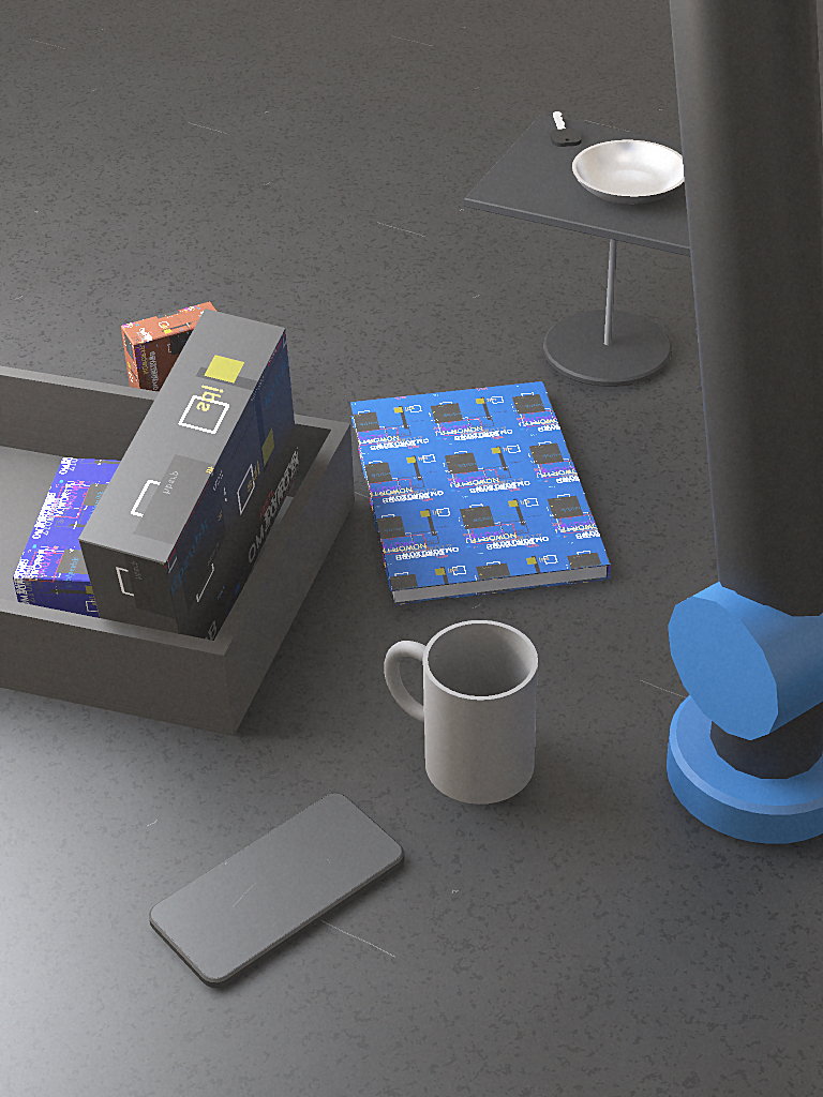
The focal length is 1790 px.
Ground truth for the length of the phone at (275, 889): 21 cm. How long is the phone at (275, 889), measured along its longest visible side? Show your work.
Actual size = 21.0 cm (from the question)
So the length is 21.0 cm.
